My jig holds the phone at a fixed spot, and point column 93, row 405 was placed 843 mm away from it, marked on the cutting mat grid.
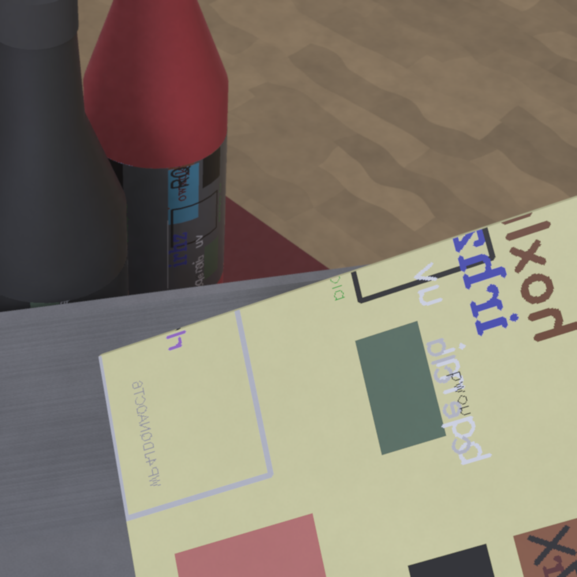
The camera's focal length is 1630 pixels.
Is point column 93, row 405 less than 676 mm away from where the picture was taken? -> no
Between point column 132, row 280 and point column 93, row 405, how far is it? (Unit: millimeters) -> approximately 134 mm
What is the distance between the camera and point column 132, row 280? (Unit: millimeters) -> approximately 959 mm
